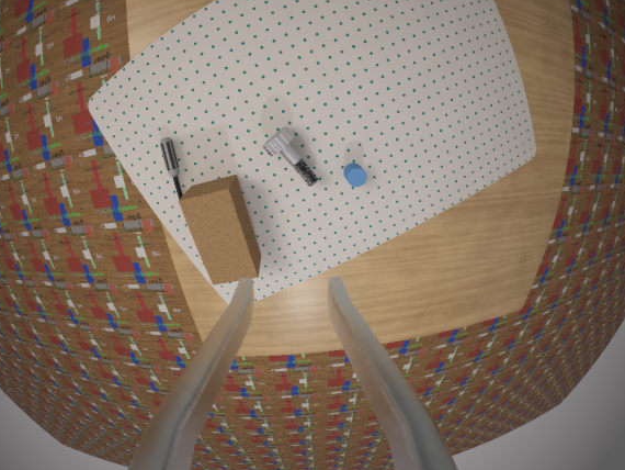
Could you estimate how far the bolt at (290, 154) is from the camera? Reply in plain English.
It's 0.326 metres away.
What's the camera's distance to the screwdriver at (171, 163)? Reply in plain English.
Estimated at 0.325 metres.
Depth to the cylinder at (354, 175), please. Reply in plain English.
It's about 0.346 metres away.
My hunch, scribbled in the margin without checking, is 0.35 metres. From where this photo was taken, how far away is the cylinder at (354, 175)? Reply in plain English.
The cylinder at (354, 175) sits about 0.346 metres away.
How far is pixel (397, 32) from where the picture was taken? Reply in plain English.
I'd estimate 0.287 metres.
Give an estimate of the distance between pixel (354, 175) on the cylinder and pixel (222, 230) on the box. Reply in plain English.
approx 0.173 metres
